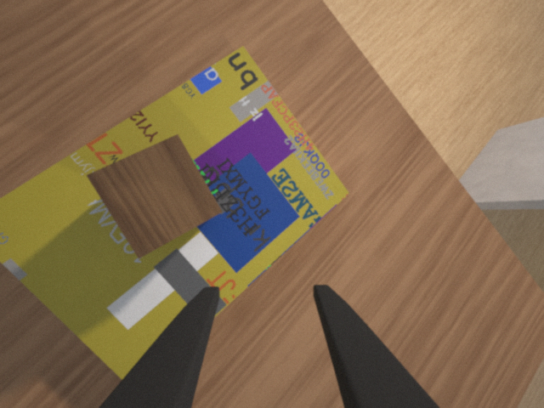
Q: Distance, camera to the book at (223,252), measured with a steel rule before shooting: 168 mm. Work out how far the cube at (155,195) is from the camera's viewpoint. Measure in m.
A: 0.118
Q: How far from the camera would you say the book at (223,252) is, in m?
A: 0.168
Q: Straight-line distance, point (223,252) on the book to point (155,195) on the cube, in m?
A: 0.065
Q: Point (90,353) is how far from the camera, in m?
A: 0.164
